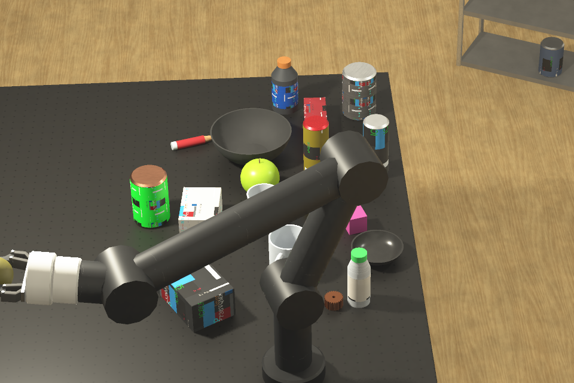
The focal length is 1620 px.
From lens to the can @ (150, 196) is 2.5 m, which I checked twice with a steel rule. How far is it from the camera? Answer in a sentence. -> The distance from the camera to the can @ (150, 196) is 2.5 m.
